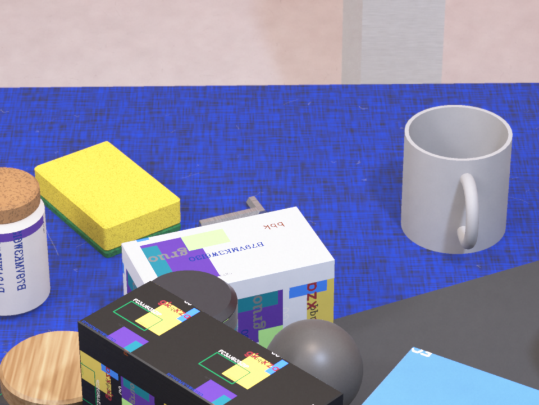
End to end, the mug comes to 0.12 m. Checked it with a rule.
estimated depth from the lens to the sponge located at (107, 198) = 1.67 m
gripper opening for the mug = 0.08 m
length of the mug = 0.12 m
